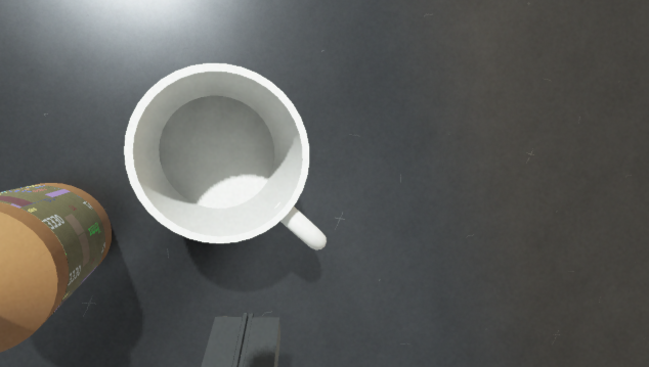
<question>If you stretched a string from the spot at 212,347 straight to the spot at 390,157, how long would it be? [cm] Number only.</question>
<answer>19.4</answer>
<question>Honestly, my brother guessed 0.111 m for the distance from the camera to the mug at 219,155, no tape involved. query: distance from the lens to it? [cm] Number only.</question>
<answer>24</answer>
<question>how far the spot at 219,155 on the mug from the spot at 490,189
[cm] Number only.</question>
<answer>20.8</answer>
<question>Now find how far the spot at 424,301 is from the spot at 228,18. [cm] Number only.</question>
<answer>24.3</answer>
